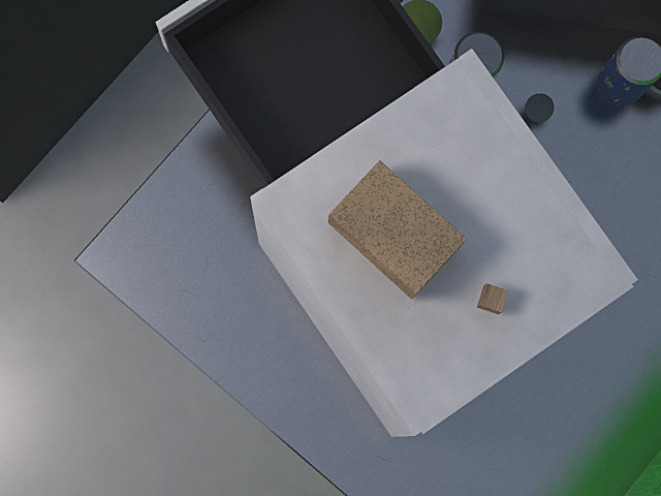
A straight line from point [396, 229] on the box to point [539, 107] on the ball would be 1.6 feet long.
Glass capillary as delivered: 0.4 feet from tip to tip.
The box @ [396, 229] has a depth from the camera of 4.7 feet.
